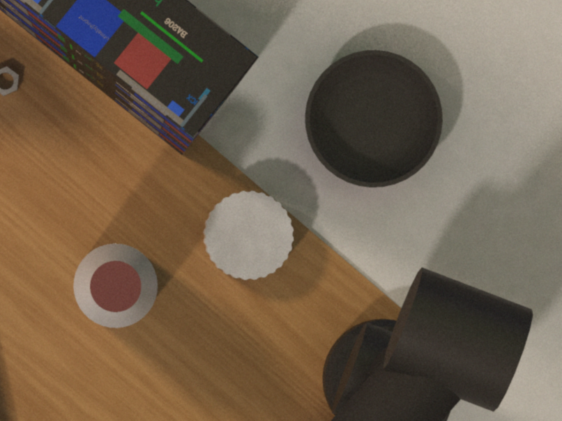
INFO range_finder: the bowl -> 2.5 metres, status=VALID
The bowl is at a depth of 2.5 metres.
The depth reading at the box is 2.1 metres.
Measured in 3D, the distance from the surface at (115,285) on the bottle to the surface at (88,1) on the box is 0.3 metres.
